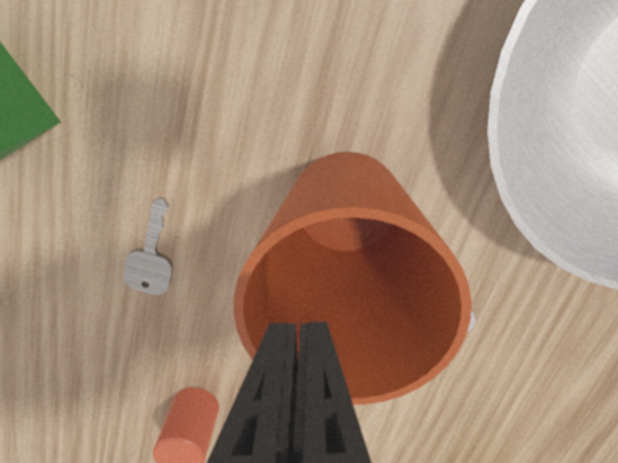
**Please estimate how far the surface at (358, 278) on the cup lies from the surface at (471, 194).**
2.5in

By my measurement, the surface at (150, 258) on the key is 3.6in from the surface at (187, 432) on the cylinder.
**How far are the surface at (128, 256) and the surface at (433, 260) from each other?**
Straight line: 5.9in.

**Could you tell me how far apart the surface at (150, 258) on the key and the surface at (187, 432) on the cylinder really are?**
I'll go with the given 3.6in.

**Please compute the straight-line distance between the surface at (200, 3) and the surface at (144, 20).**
It comes to 1in.

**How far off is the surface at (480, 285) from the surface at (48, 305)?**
Straight line: 8.8in.

